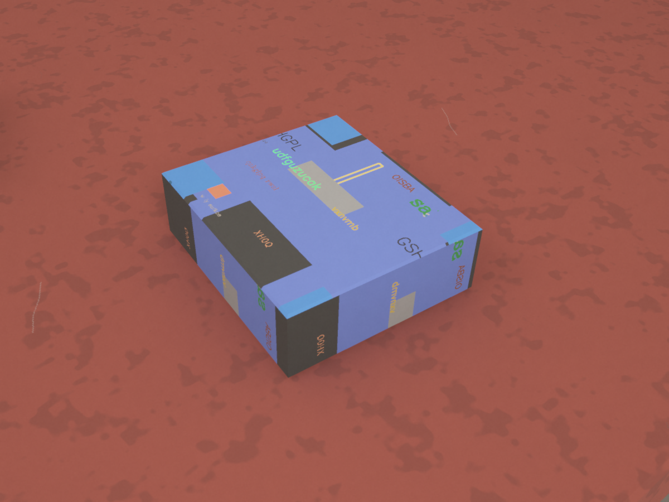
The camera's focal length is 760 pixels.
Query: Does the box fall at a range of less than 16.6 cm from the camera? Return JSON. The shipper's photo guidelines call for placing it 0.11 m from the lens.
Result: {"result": false}
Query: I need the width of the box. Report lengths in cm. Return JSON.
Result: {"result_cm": 8}
